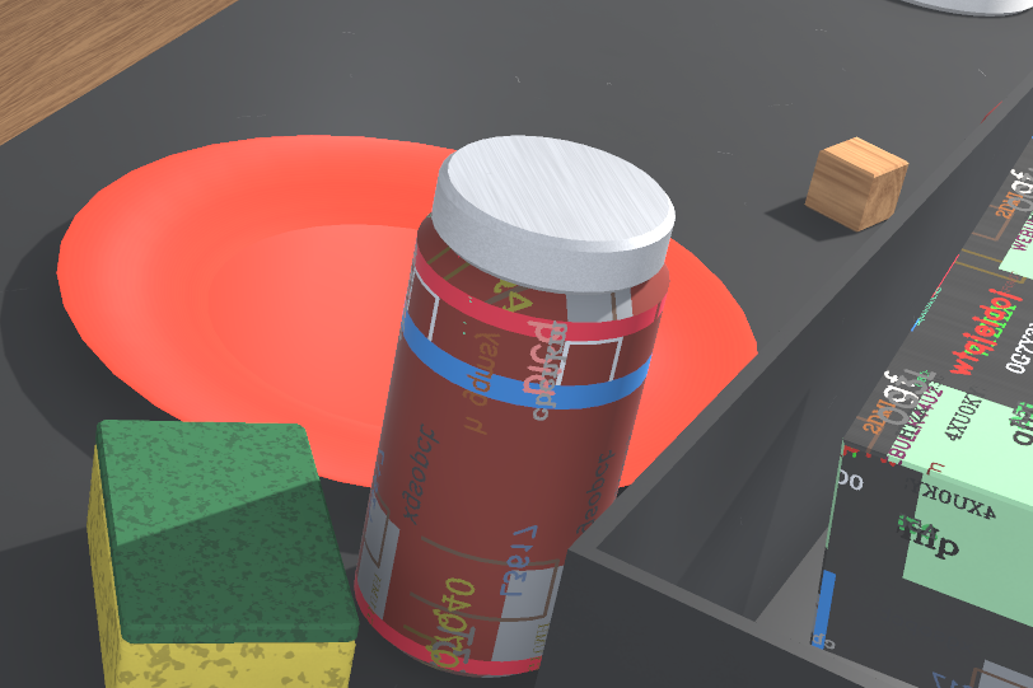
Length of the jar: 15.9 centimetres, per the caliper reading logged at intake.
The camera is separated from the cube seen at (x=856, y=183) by 93.8 centimetres.
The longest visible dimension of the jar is 15.9 centimetres.
